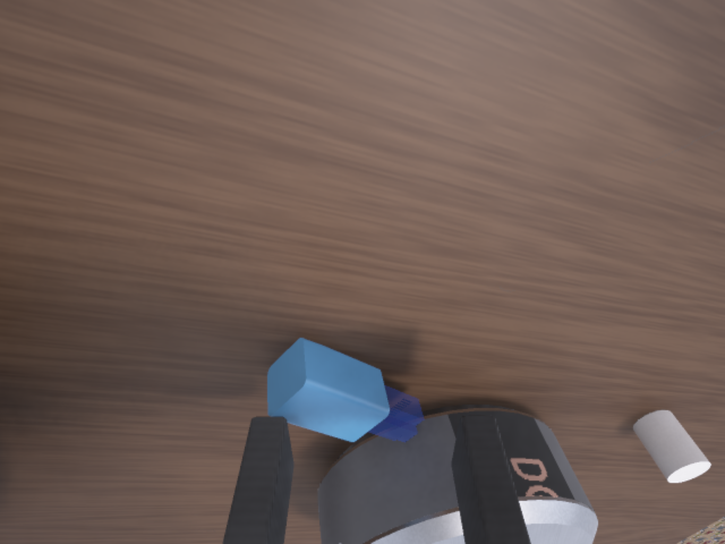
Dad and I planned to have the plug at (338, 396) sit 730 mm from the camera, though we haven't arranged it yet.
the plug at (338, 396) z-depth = 102 mm
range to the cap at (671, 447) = 154 mm
